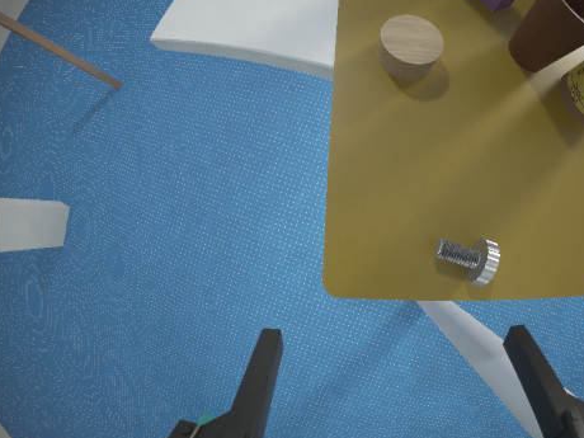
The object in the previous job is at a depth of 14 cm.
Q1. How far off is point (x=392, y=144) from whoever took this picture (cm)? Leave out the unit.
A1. 23.1

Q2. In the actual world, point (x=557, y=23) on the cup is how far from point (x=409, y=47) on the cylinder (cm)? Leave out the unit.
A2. 13.3

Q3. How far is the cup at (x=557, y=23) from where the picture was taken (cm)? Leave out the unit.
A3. 12.3

